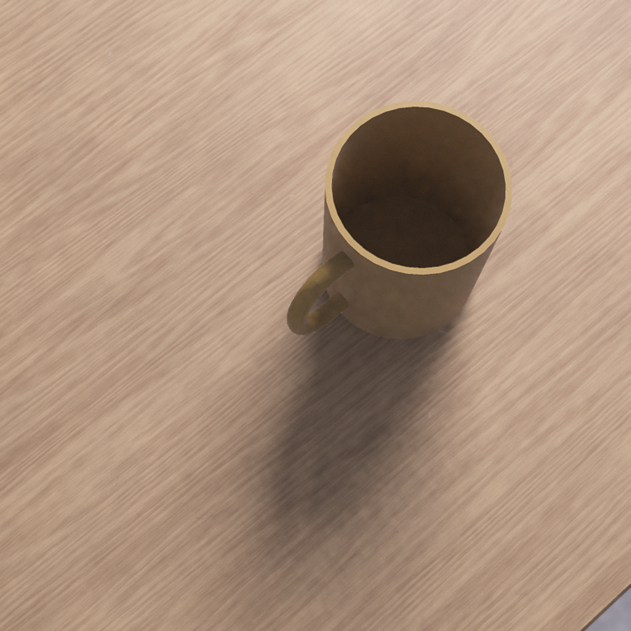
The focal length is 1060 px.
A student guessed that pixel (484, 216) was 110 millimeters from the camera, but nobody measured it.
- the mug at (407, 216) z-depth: 600 millimeters
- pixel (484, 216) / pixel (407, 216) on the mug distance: 66 millimeters
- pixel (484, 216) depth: 543 millimeters
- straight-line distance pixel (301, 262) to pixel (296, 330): 81 millimeters
